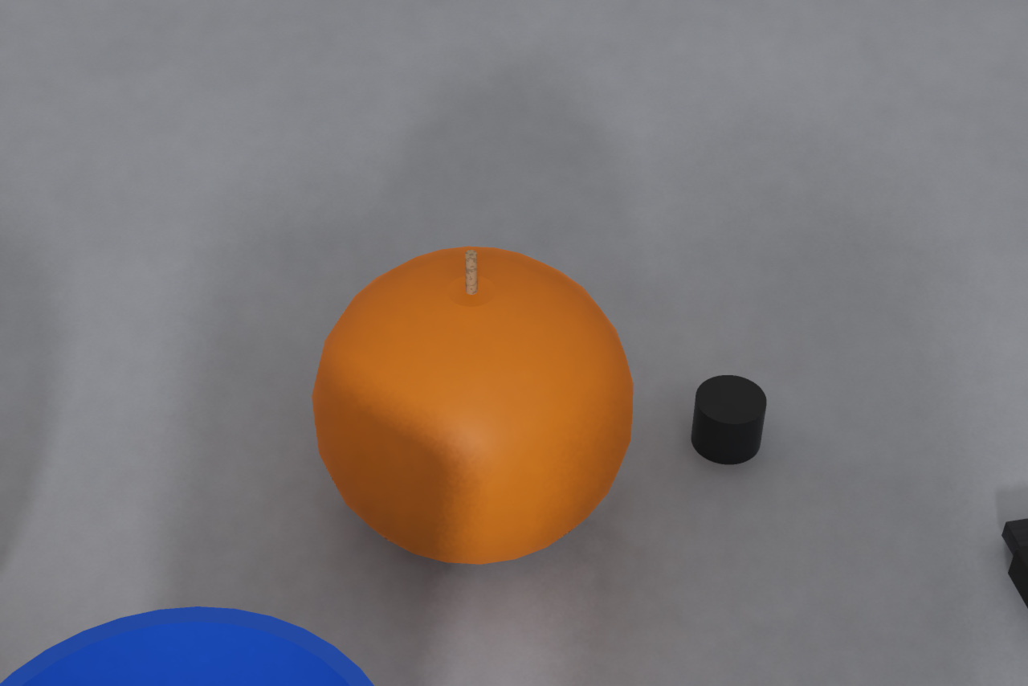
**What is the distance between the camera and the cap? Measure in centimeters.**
It's 38.4 cm away.

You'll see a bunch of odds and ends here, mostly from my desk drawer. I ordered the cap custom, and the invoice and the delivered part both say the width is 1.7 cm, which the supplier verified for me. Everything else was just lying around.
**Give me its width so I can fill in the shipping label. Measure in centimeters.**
1.7 cm wide.

